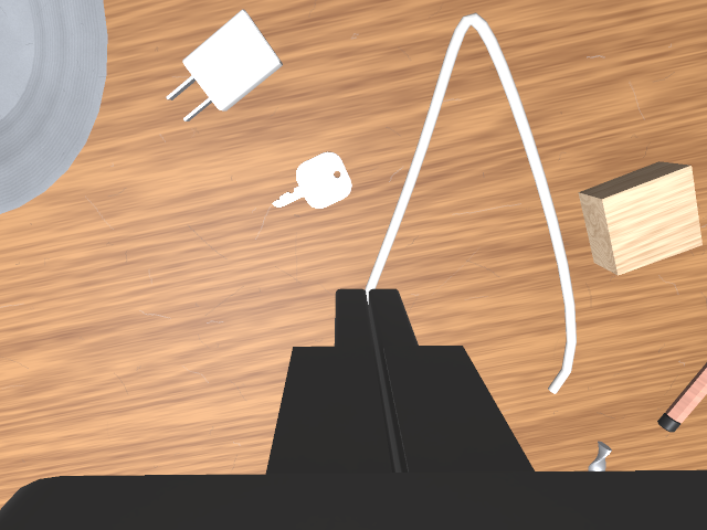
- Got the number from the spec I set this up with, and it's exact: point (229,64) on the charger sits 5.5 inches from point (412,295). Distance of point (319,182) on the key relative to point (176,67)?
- approx. 3.2 inches
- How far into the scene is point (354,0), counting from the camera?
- approx. 7.3 inches
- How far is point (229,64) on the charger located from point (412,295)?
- 5.5 inches
